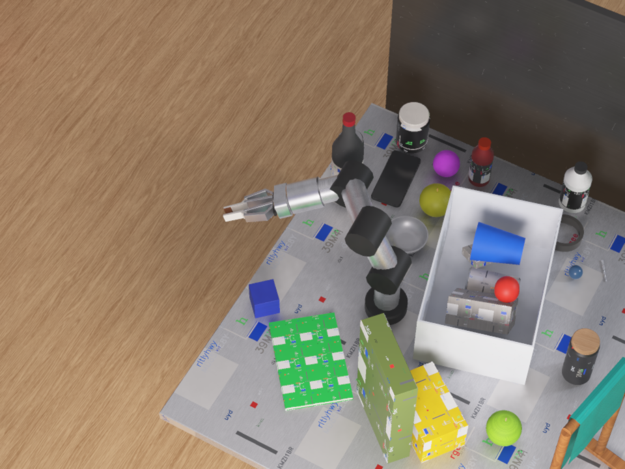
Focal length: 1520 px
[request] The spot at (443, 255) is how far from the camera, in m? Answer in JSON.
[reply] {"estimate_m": 3.64}
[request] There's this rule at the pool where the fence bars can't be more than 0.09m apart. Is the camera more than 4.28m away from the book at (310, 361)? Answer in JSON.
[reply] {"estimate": false}
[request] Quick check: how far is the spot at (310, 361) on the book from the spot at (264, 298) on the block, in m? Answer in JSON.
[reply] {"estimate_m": 0.18}
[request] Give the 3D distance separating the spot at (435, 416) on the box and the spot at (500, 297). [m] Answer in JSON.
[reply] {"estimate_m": 0.32}
